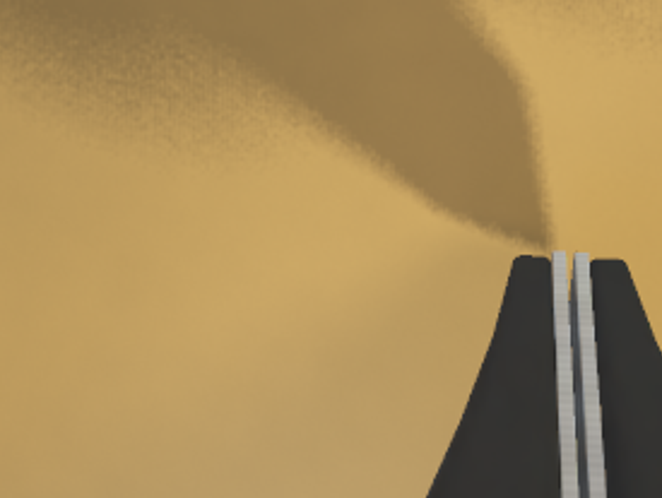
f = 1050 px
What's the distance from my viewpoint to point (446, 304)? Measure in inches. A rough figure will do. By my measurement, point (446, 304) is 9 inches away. 9
